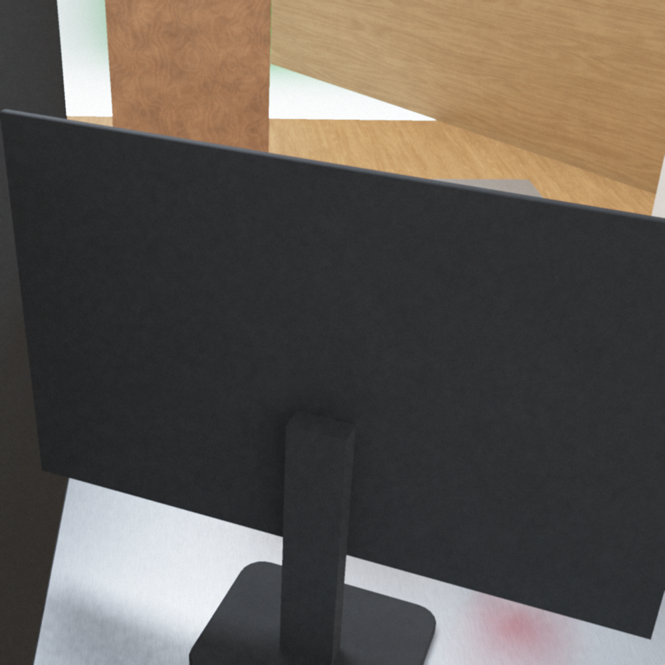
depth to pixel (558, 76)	506.8 cm
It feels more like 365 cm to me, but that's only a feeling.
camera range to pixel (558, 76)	506.8 cm
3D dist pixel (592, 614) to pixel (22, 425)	98.1 cm
